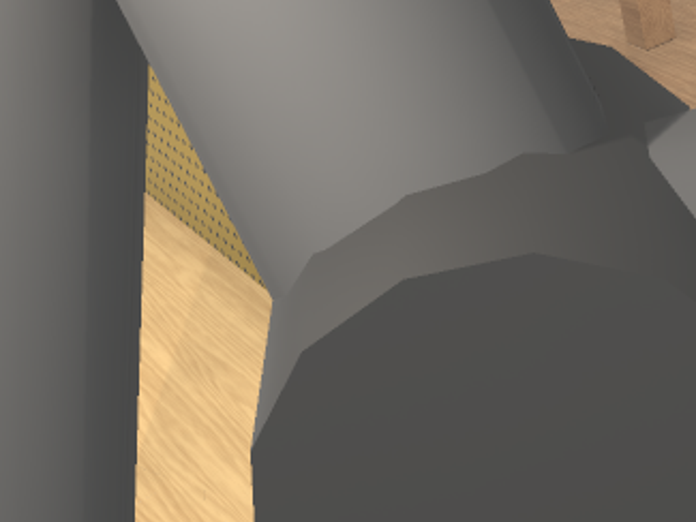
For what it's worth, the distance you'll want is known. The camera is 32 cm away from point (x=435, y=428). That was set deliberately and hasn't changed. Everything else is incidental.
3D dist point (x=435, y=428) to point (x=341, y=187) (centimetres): 4.6
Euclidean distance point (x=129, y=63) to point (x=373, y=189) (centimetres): 10.2
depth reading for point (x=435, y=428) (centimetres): 32
